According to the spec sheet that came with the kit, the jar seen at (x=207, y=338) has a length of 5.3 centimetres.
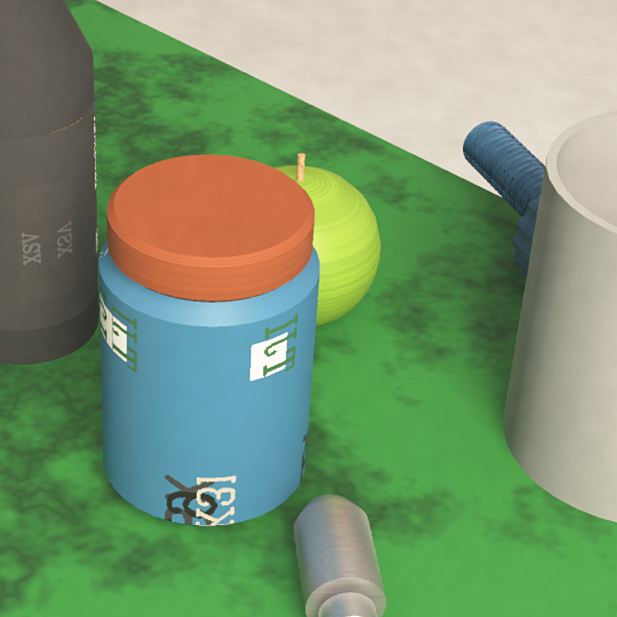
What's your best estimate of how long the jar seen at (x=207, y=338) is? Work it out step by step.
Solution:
Real size ≈ 5.3 cm (your figure)
There's nothing to calculate: the length is 5.3 cm.
